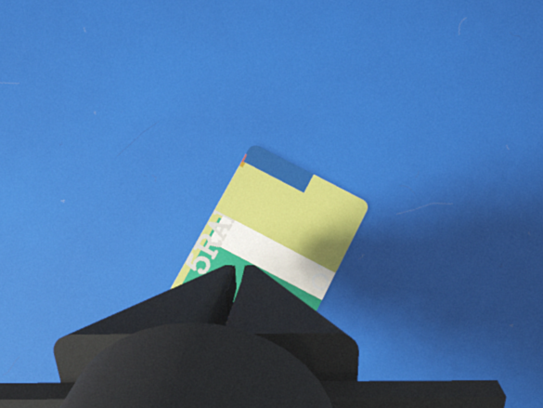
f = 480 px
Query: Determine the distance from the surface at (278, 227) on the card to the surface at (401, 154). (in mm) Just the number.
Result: 59
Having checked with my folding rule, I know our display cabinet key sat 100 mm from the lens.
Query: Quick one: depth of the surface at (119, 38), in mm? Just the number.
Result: 206
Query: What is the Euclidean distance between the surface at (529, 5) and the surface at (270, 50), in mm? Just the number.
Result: 116
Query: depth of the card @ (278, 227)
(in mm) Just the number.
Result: 190
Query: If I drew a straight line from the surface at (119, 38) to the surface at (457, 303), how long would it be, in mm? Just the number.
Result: 176
